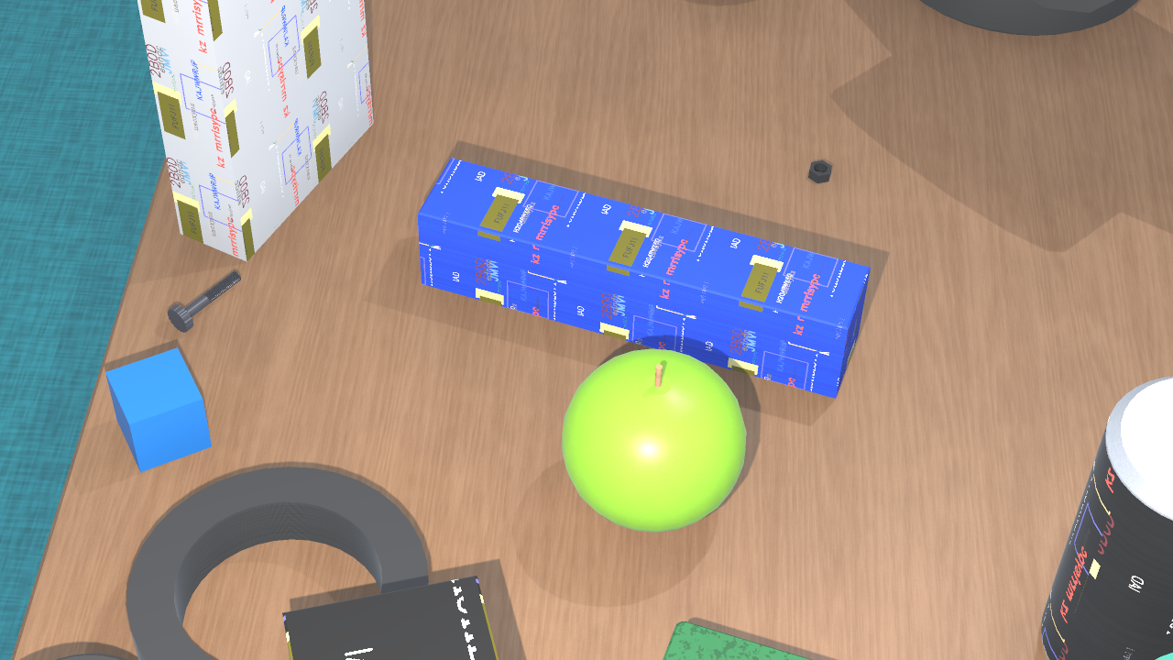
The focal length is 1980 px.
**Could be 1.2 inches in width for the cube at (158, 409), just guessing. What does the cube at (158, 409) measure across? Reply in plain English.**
My estimate is 1.4 inches.

